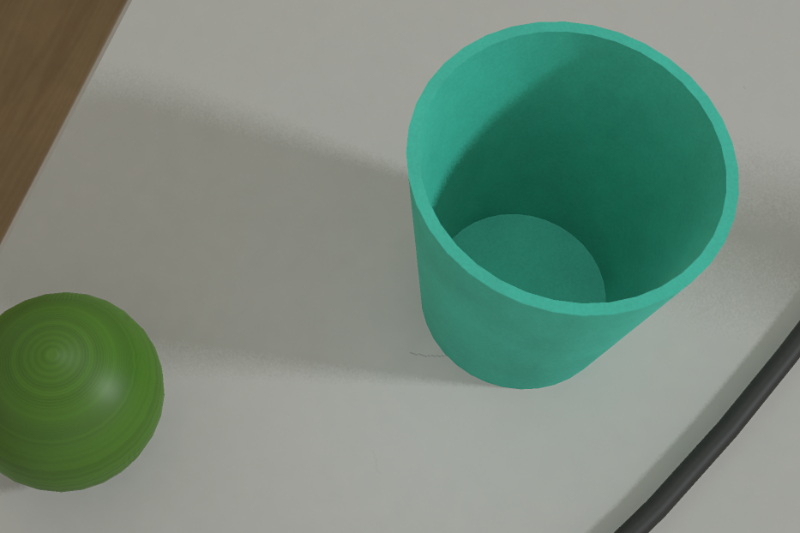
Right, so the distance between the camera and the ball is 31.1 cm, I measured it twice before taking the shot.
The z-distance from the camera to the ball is 31.1 cm.
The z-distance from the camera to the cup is 37.8 cm.
